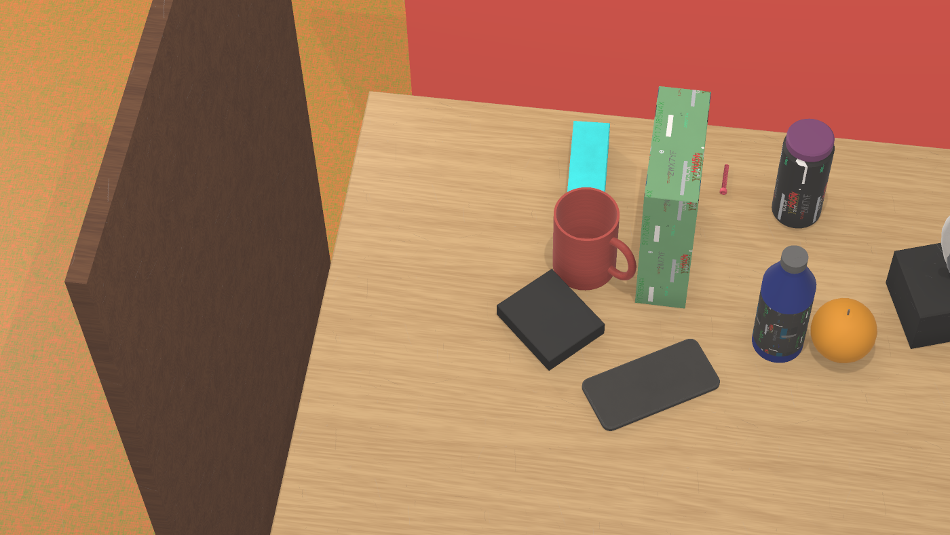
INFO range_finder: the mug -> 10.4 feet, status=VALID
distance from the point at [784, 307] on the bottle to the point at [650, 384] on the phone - 0.9 feet
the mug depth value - 10.4 feet
